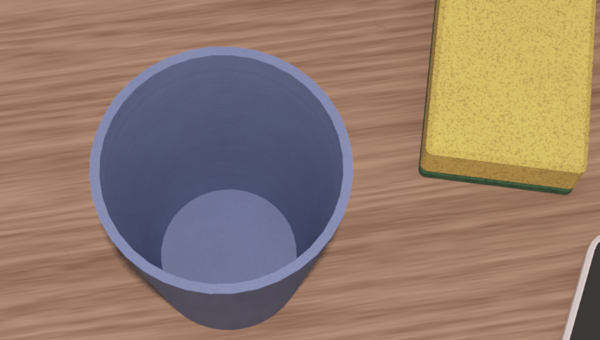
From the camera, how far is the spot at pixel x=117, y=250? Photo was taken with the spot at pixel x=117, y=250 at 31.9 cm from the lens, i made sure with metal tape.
31.9 cm

